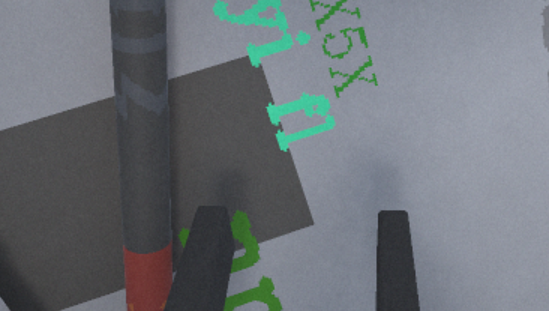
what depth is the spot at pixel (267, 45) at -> approx. 11.6 cm
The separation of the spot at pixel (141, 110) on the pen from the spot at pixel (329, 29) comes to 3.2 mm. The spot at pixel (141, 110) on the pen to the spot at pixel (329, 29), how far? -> It looks closer to 3.2 cm, so I'd double-check that 3.2 mm.
